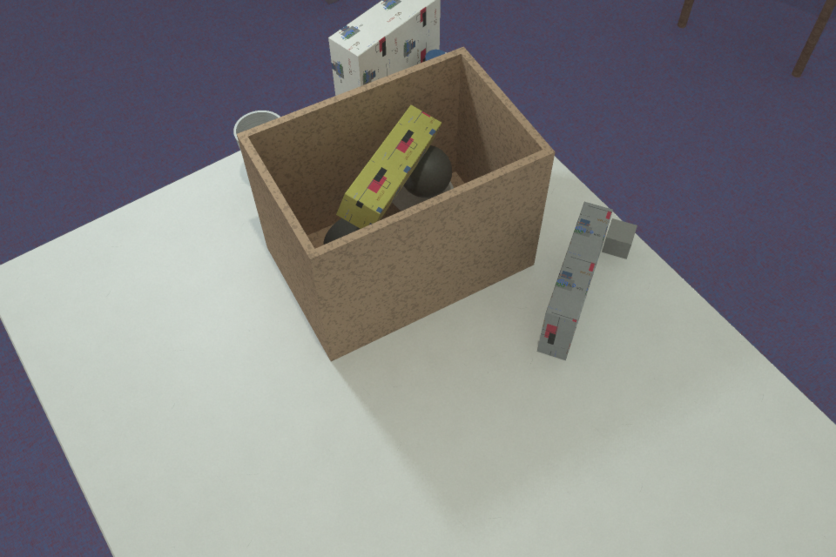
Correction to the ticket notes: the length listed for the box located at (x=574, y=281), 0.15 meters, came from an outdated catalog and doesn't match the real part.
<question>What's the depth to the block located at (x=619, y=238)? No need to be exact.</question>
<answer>The camera is 1.09 meters from the block located at (x=619, y=238).</answer>
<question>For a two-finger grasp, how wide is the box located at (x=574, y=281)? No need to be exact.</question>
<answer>Approximately 0.04 meters.</answer>
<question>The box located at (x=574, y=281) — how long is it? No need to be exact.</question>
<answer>around 0.2 meters</answer>
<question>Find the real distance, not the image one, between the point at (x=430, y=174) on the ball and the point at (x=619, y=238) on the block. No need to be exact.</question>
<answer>I'd say 0.27 meters.</answer>
